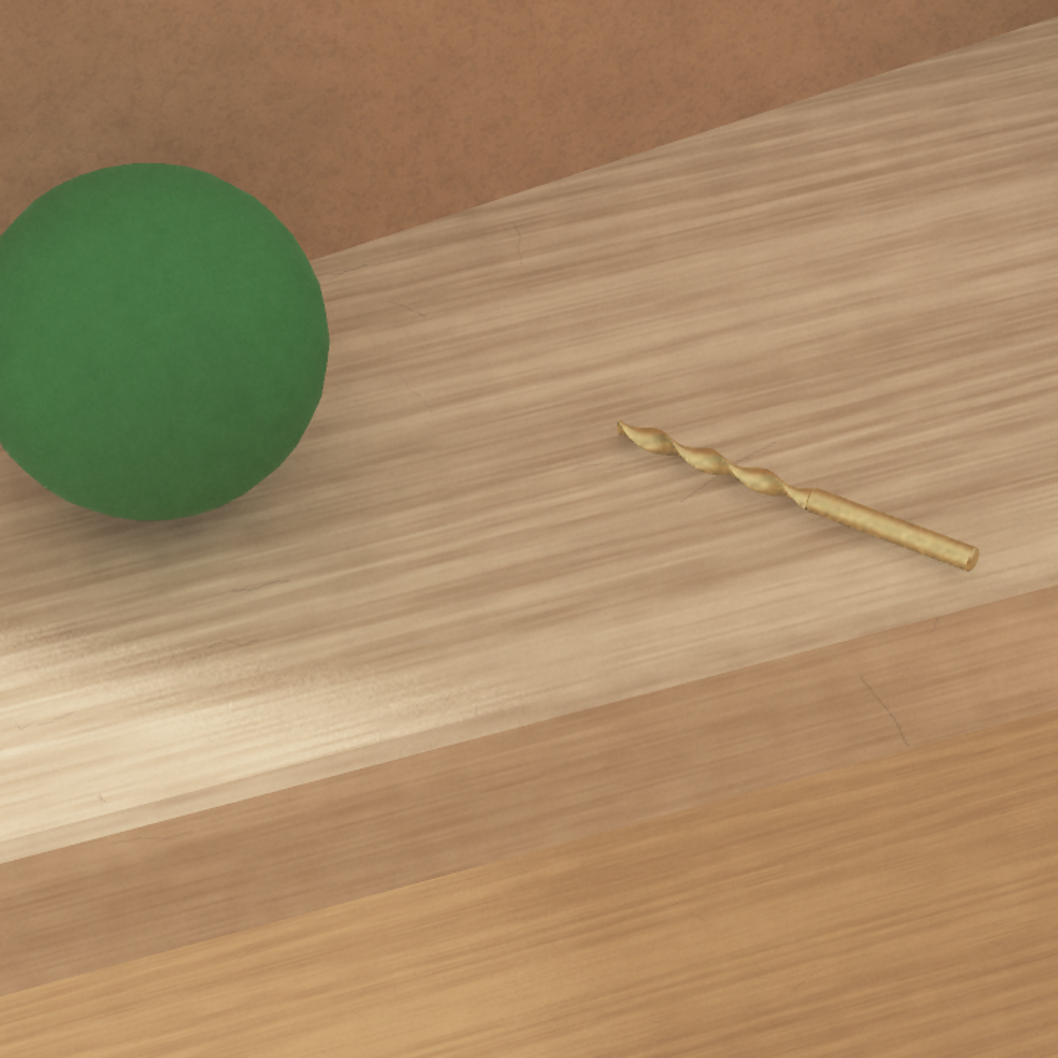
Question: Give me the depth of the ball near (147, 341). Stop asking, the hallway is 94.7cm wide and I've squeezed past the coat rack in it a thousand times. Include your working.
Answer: True size ≈ 4.9 cm
Endpoints: (20, 214), (275, 468)
Apparent size = sqrt((275 - 20)^2 + (468 - 214)^2) = 360 px
Focal length ≈ 3390 px
Depth = focal length * true size / apparent size = 3390 * 4.9 / 360 = 46.1 cm
